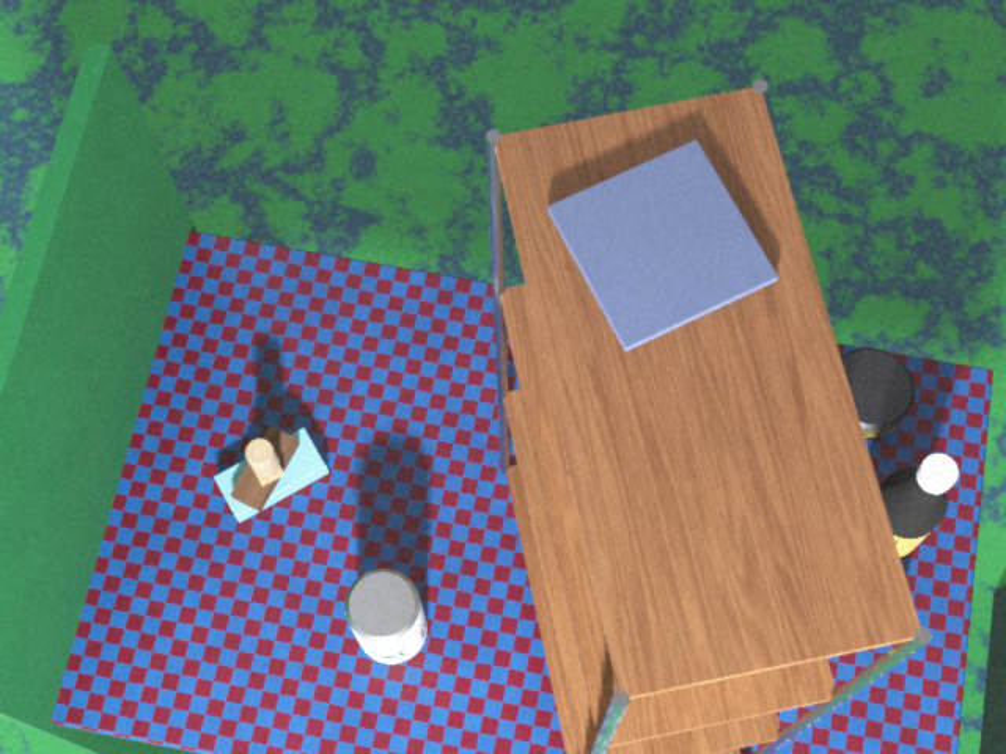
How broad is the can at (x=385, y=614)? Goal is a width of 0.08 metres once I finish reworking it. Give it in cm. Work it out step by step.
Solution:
Distance from the camera ≈ 136.7 cm
Edge pixels: (353, 632), (418, 600)
Size in pixels = sqrt((418 - 353)^2 + (632 - 600)^2) = 72 px
Focal length ≈ 1560 px
Real size = distance from the camera * size in pixels / focal length = 136.7 * 72 / 1560 = 6.3 cm
